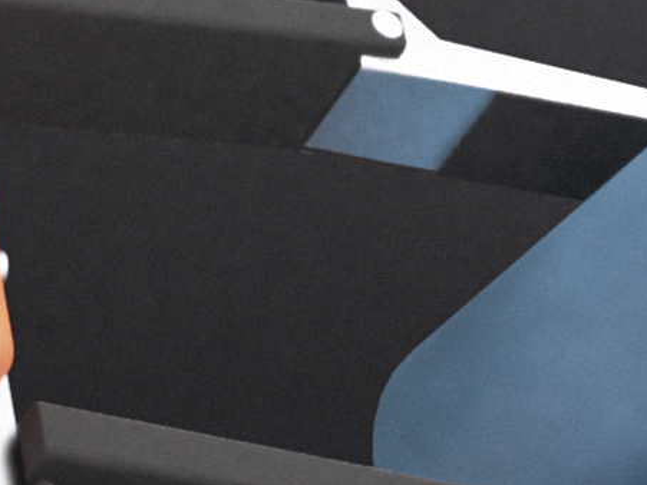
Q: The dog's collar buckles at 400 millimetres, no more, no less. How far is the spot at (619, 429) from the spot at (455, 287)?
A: ~254 millimetres
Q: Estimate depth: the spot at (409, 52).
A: ~490 millimetres
